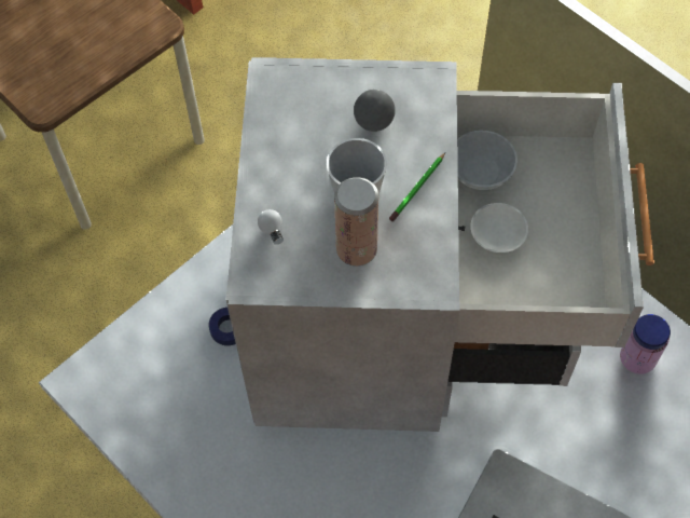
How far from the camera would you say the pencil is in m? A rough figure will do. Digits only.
1.5

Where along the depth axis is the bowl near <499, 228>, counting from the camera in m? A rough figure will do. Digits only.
1.7

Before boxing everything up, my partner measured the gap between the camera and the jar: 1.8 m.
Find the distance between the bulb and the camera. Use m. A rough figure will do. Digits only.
1.5

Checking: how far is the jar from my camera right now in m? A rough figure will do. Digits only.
1.8

